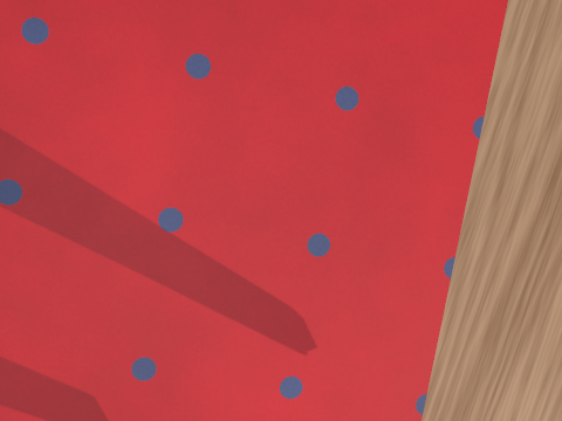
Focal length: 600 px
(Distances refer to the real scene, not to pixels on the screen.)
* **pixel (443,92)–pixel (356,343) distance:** 3 inches
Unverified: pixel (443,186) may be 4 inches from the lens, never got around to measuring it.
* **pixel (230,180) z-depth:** 6 inches
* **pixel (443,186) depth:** 6 inches
